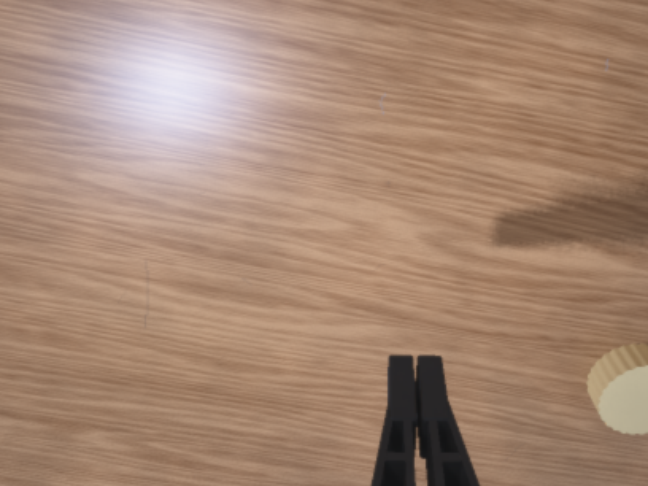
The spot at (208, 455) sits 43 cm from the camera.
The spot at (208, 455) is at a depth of 43 cm.
